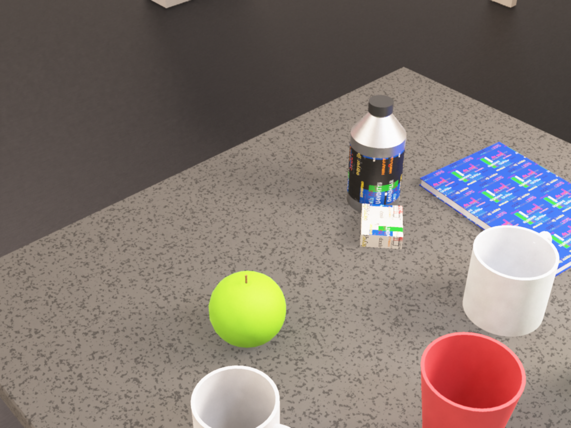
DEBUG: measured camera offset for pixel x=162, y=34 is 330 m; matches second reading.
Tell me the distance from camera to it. 330 m can't be right. It looks like about 333.6 cm.
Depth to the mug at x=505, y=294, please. Approximately 81.8 cm.
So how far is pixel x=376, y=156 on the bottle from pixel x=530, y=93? Somewhere around 216.5 cm.
